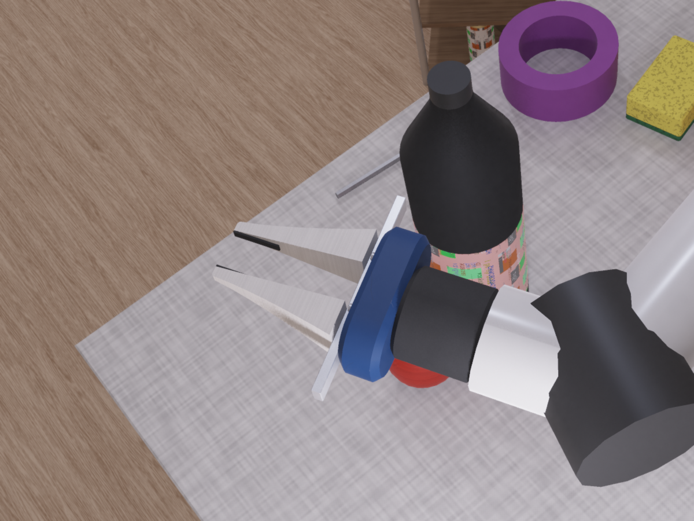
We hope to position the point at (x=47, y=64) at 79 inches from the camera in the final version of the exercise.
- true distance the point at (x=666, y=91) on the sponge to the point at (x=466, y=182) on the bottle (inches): 14.3
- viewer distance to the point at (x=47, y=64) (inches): 101.9
